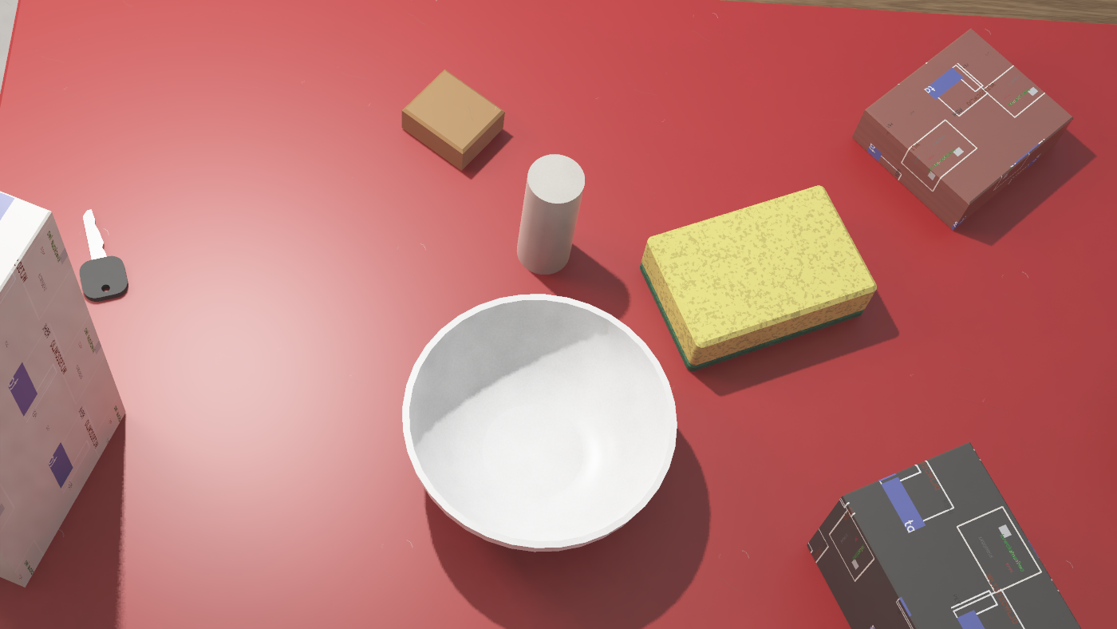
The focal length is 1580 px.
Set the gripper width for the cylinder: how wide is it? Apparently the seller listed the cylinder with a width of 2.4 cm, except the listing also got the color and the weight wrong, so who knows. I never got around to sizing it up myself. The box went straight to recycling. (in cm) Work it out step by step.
Distance from the camera ≈ 74.1 cm
Edge pixels: (523, 210), (577, 218)
Size in pixels = √((577 − 523)² + (218 − 210)²) = 55 px
Physical size = distance from the camera × size in pixels ÷ focal length = 74.1 × 55 ÷ 1580 = 2.6 cm
